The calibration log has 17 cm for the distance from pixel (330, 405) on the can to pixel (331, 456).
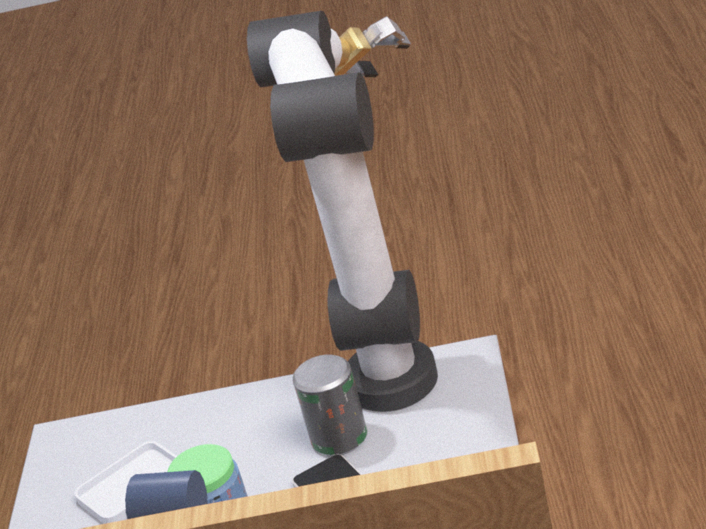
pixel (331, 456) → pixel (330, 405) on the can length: 17 cm
